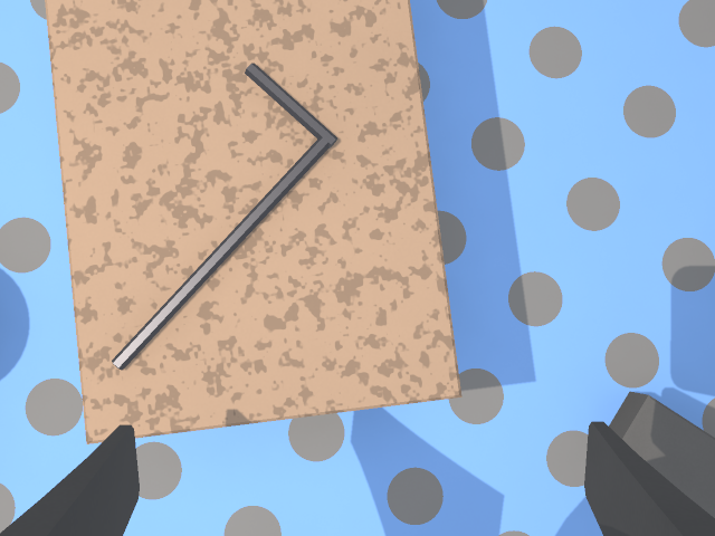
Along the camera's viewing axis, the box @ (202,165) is 20.8 centimeters out.
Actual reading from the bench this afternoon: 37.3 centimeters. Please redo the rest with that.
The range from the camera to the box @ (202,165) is 37.3 centimeters.
